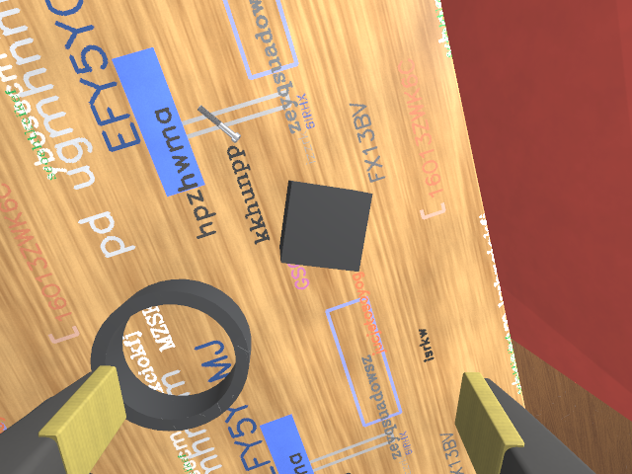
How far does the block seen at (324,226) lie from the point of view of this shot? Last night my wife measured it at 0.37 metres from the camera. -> 0.37 metres
